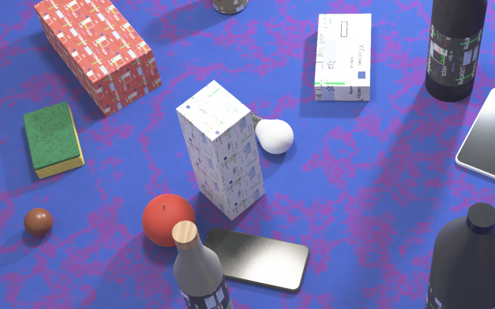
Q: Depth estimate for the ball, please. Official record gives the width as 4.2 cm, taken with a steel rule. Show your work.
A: Physical size = 4.2 cm (your figure)
Endpoints: (23, 222), (52, 222)
Size in the image = 52 - 23 = 29 px
Focal length ≈ 870 px
Depth = focal length * physical size / size in the image = 870 * 4.2 / 29 = 126.0 cm
